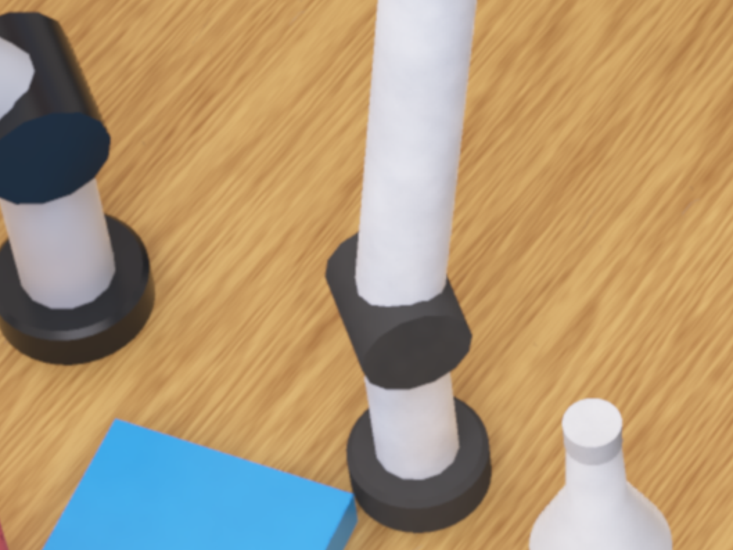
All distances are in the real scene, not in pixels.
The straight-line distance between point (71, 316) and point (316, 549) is 0.2 meters.
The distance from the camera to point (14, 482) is 2.3 meters.
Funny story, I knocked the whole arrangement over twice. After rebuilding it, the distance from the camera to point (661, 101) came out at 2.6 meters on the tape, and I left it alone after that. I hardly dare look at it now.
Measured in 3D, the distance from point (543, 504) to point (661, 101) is 0.3 meters.
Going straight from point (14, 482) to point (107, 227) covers 0.2 meters.
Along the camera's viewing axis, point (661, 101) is 2.6 meters out.
